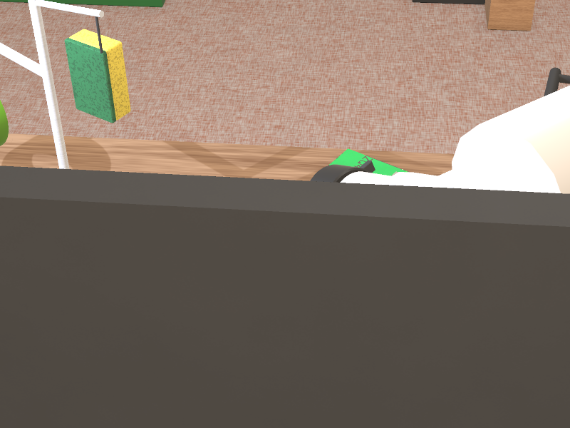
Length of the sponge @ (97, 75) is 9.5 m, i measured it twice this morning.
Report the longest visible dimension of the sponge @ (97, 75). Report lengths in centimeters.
It looks closer to 9.5 cm, so I'd double-check that 9.5 m.
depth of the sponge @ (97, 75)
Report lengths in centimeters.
104.7 cm
